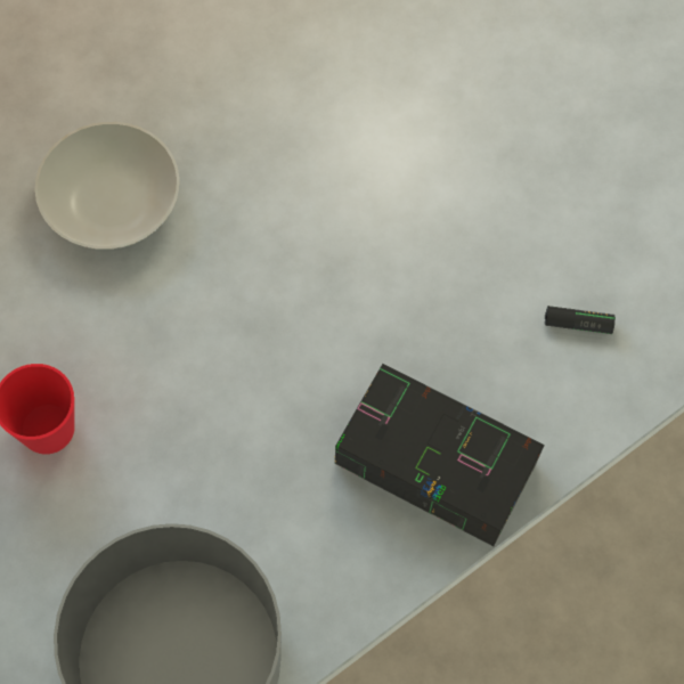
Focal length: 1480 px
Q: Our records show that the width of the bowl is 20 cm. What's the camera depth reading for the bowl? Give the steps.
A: Physical span ~ 20.0 cm (as stated)
Edges: (35, 185), (178, 185)
Span in the image = 178 - 35 = 143 px
Depth = focal length * physical span / span in the image = 1480 * 20.0 / 143 = 207.0 cm
